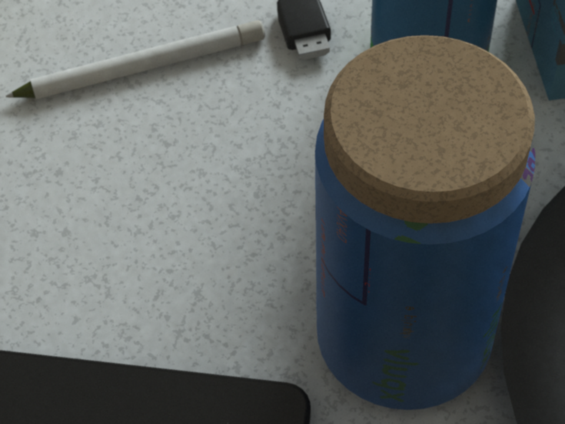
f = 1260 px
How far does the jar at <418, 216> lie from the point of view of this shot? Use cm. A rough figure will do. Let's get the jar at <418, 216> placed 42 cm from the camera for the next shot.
~36 cm

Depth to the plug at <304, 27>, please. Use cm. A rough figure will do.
~56 cm

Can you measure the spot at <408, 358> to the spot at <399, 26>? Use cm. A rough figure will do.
~15 cm

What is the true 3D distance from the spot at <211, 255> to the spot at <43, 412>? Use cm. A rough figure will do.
~9 cm

